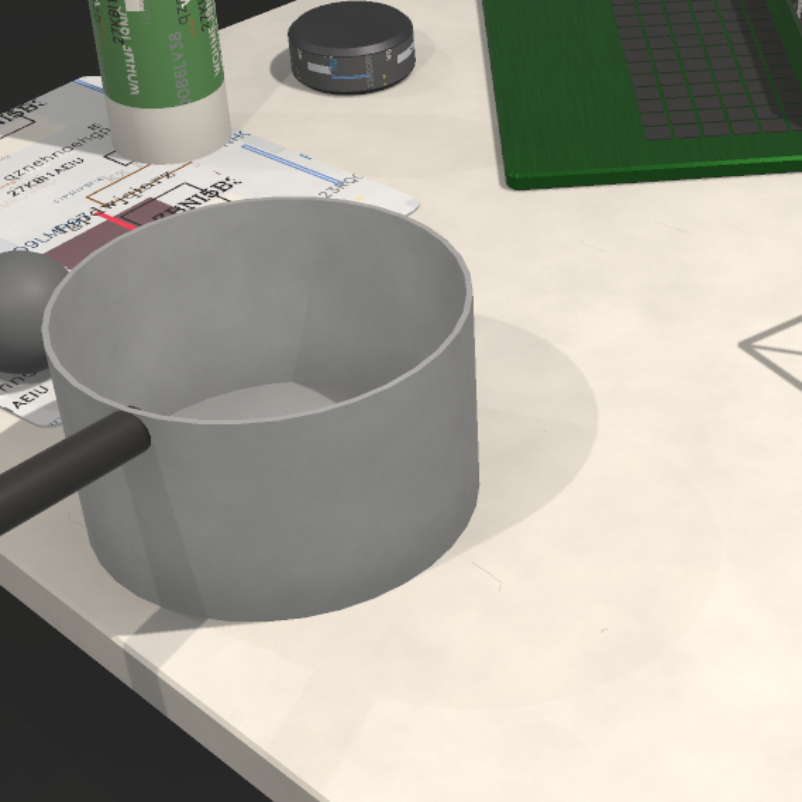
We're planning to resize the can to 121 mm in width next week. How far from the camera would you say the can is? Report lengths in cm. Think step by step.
Real span ≈ 8.2 cm
Opposite edges: (291, 54), (413, 41)
Span in the image = √((413 − 291)² + (54 − 41)²) = 123 px
Focal length ≈ 2100 px
Depth = focal length × real span ÷ span in the image = 2100 × 8.2 ÷ 123 = 140.0 cm
